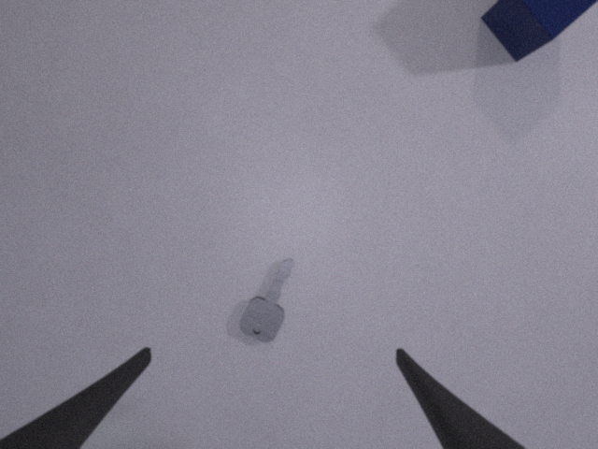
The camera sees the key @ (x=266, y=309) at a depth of 21 cm.
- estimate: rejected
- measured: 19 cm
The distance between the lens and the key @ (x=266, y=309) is 19 cm.
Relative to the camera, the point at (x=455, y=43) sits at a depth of 18.5 cm.
